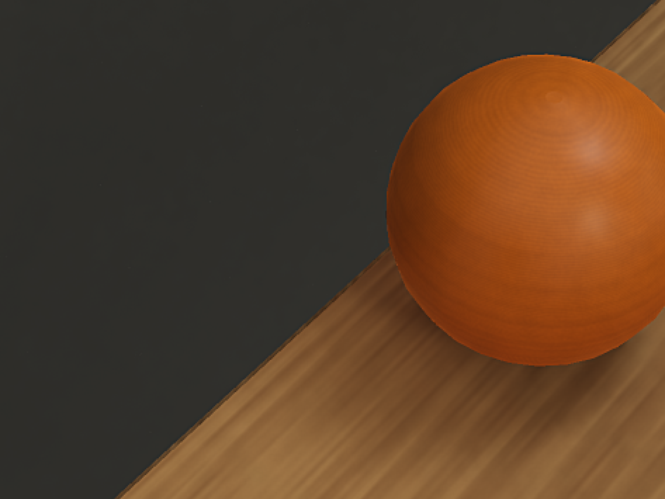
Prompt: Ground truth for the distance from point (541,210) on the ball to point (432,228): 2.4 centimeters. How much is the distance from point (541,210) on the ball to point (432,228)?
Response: 2.4 centimeters.

